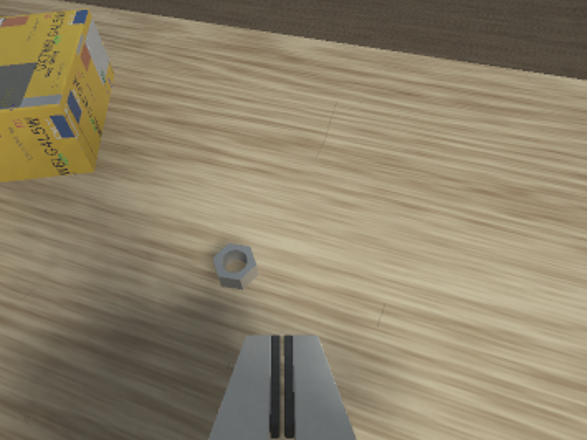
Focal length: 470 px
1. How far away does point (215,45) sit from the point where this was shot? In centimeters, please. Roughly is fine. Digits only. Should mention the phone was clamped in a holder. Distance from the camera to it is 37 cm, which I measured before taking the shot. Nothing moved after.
37
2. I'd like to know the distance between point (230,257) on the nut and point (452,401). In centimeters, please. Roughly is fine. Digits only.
12
